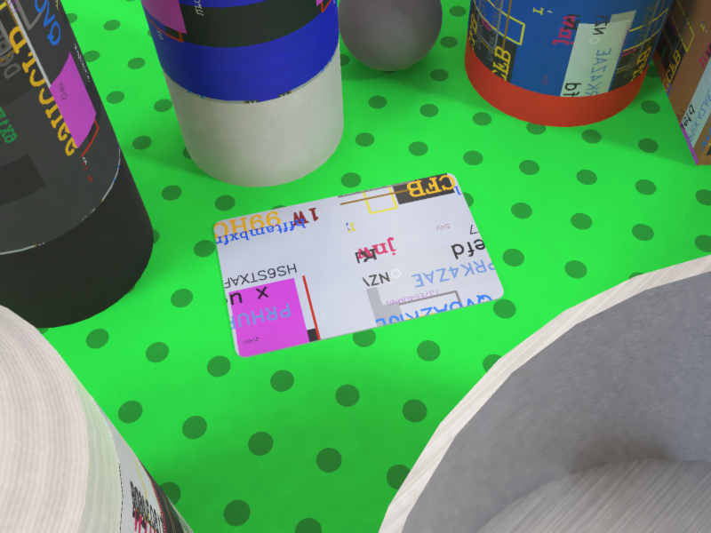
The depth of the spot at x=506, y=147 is 28 cm.
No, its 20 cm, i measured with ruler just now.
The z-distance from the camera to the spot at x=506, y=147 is 20 cm.
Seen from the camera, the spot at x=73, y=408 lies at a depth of 7 cm.
